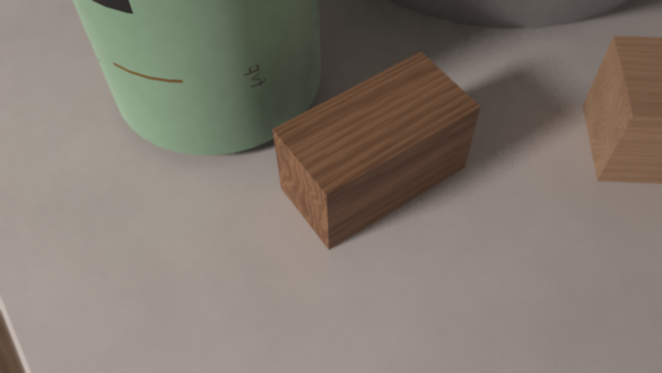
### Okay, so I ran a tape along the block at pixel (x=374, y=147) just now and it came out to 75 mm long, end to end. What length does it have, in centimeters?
According to the information above, 7.5 cm.

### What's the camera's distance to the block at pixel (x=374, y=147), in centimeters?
The camera is 22.3 cm from the block at pixel (x=374, y=147).

